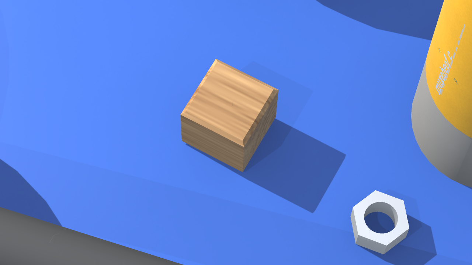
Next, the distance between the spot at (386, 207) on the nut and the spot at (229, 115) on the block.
Around 6.9 centimeters
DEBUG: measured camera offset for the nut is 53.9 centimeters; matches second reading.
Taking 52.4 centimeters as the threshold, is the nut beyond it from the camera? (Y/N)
Y
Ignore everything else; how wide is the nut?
Around 2.3 centimeters
